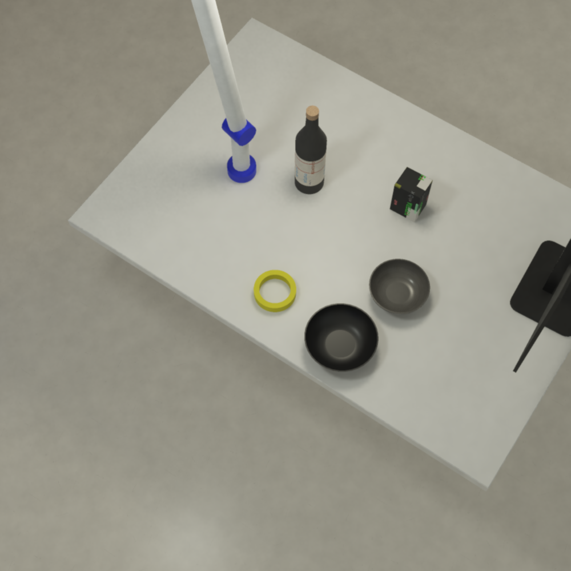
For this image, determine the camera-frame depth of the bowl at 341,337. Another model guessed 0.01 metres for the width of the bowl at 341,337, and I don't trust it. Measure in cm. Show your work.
Real span: about 17.1 cm
Opposite edges: (304, 337), (378, 337)
Apparent span = 378 - 304 = 74 px
Focal length: about 940 px
Depth = focal length * real span / apparent span = 940 * 17.1 / 74 = 217.2 cm
